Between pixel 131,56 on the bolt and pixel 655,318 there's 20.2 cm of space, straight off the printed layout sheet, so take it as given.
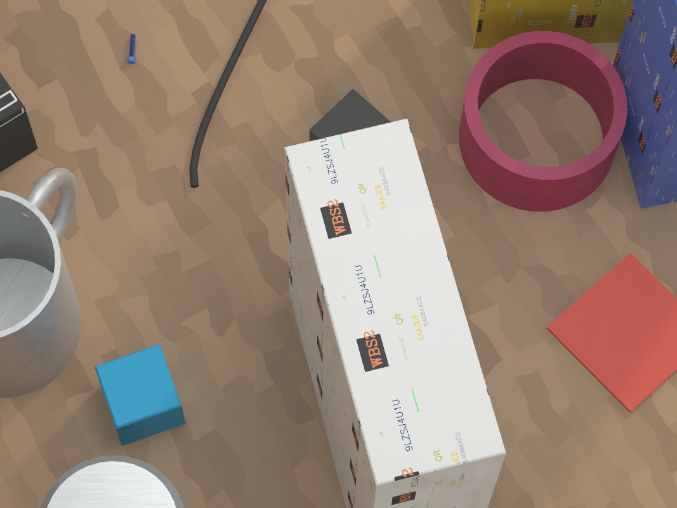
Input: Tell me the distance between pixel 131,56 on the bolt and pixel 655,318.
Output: 20.2 cm
